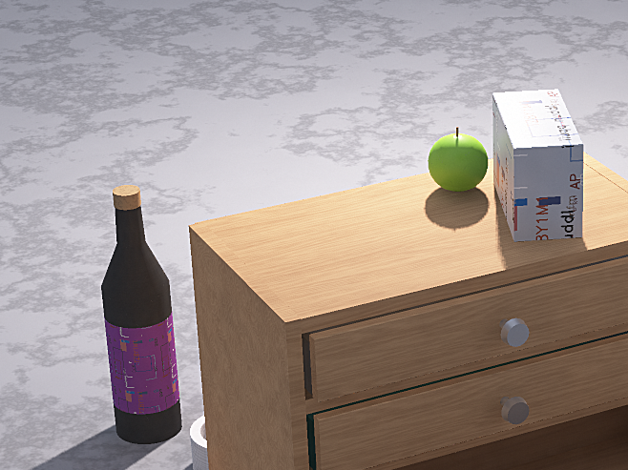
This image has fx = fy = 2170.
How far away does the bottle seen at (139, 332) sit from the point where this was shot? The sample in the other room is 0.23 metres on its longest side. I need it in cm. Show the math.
Actual size: about 30.7 cm
Edges: (126, 185), (149, 443)
Size in pixels = sqrt((149 - 126)^2 + (443 - 185)^2) = 259 px
Distance from the camera = focal length * actual size / size in pixels = 2170 * 30.7 / 259 = 257.2 cm
